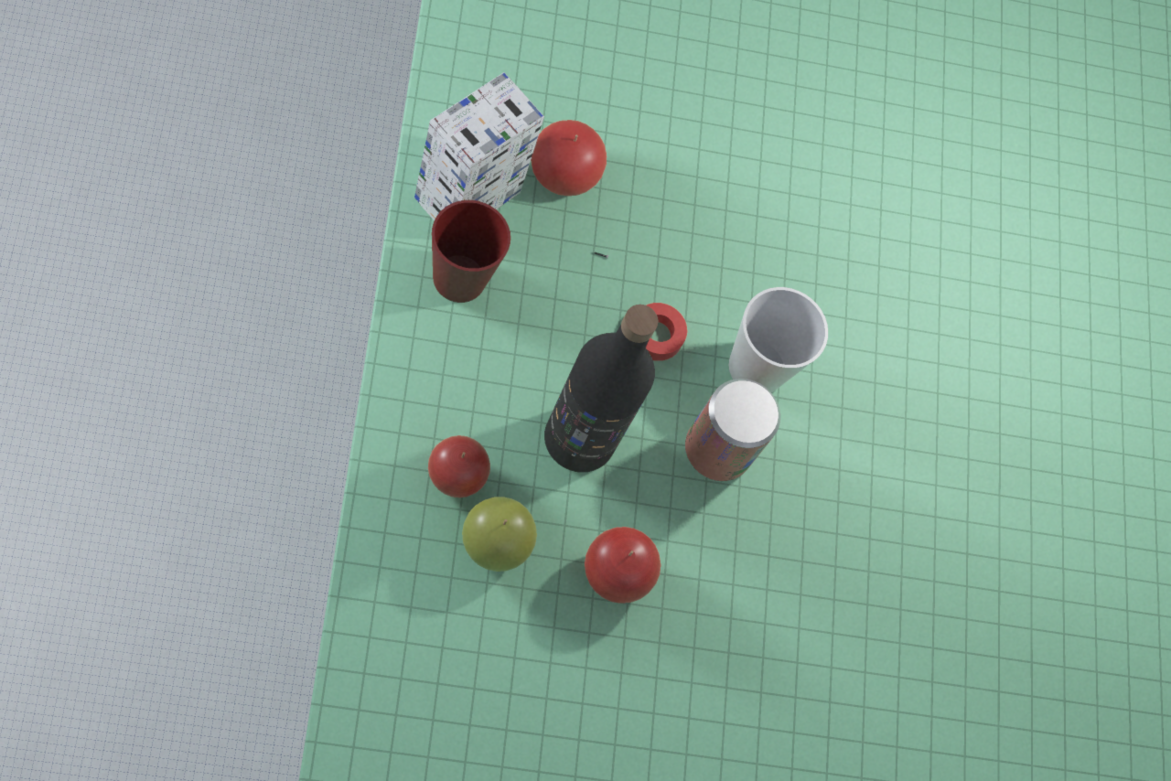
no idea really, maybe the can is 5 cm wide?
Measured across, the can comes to 7 cm.
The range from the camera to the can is 177 cm.
